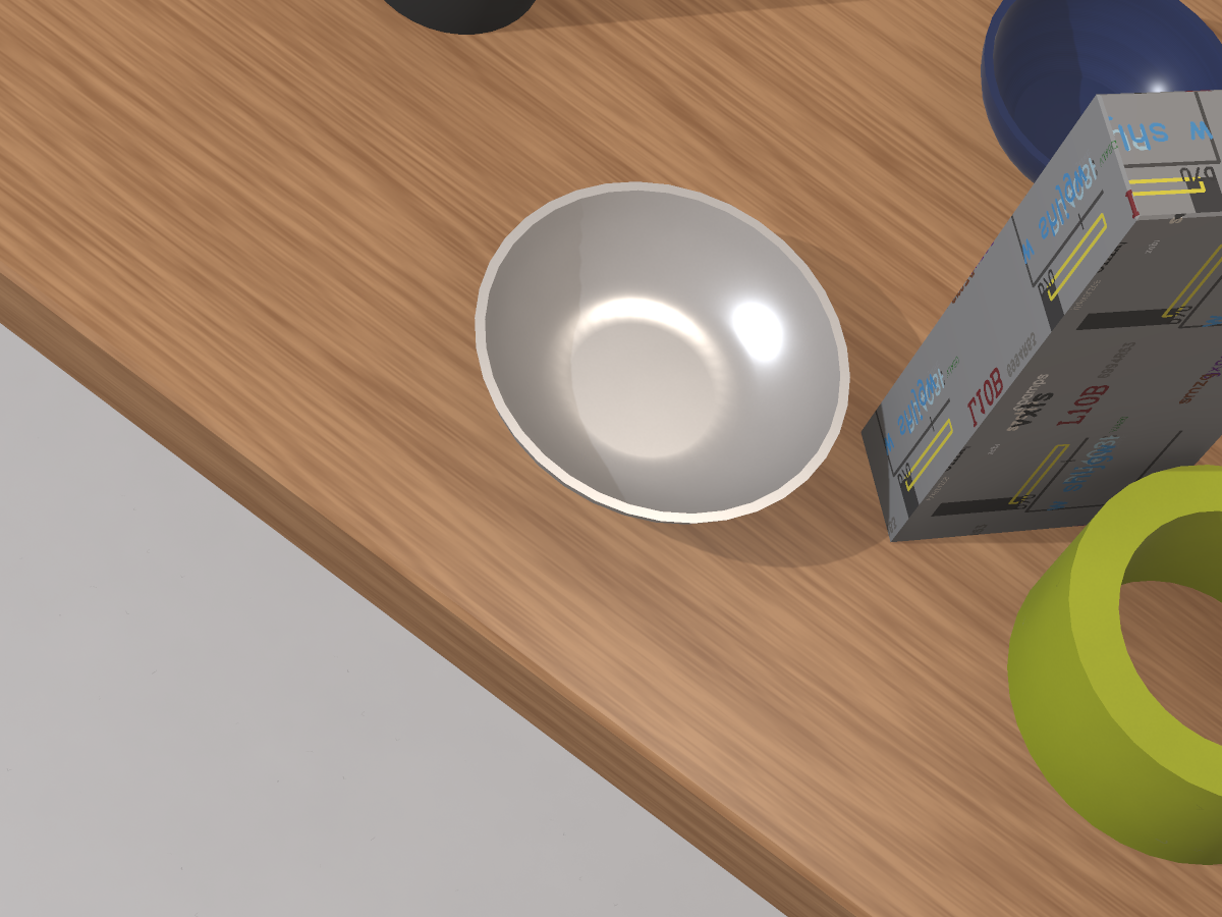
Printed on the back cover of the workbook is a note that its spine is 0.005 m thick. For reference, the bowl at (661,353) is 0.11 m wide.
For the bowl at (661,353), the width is 0.11 m.
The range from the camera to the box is 0.81 m.
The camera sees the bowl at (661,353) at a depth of 0.92 m.
